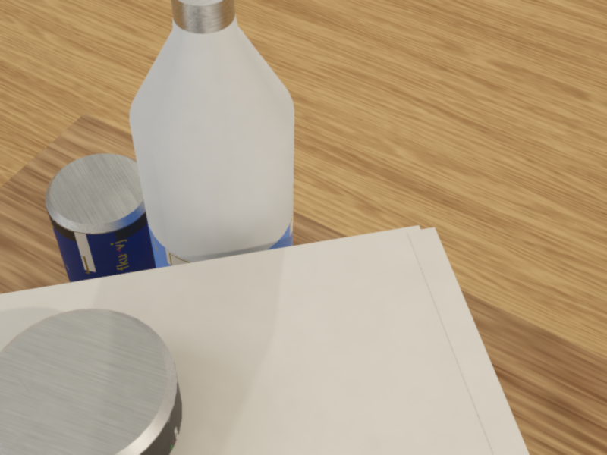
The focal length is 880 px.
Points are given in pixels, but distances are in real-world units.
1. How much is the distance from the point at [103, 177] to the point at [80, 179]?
0.6 inches
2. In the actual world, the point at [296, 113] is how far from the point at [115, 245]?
44.8 inches
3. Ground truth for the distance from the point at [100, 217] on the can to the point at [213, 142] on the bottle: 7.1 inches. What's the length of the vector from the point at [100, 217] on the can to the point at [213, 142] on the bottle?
7.1 inches
